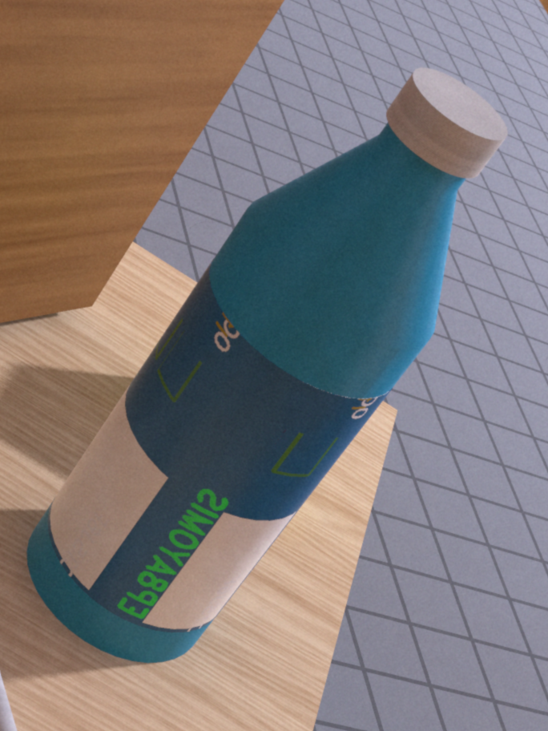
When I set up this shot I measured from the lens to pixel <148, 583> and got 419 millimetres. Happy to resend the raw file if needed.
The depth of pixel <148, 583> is 419 millimetres.
